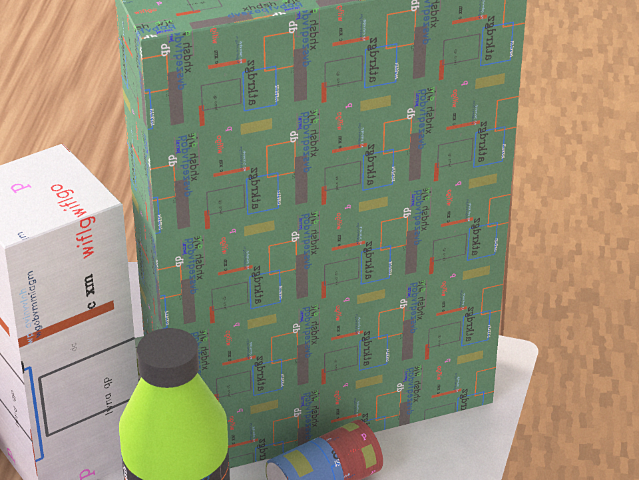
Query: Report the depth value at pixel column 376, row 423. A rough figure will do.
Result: ~102 centimeters
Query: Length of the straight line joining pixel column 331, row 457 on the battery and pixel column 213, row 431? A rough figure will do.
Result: ~13 centimeters
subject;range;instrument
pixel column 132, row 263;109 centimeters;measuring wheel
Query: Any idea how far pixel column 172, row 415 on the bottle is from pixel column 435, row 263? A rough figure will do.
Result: ~20 centimeters
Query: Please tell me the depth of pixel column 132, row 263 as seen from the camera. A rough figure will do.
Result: 109 centimeters
